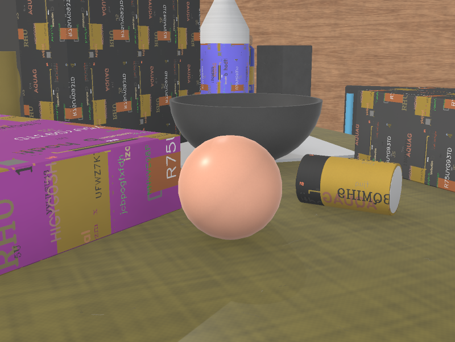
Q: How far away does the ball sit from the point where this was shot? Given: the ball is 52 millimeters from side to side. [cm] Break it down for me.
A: True size ≈ 5.2 cm (from the question)
Opposite edges: (178, 187), (281, 187)
Size in the image = 281 - 178 = 103 px
Focal length ≈ 560 px
Depth = focal length × true size / size in the image = 560 × 5.2 / 103 = 28.3 cm
